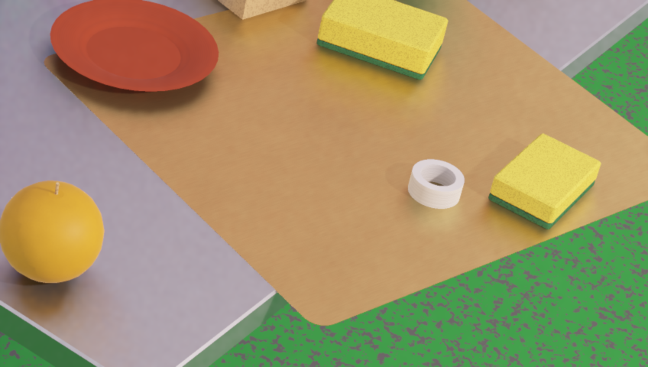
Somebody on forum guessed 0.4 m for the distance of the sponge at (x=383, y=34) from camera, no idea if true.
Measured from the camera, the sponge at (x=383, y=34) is 1.8 m away.
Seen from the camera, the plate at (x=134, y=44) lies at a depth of 1.8 m.
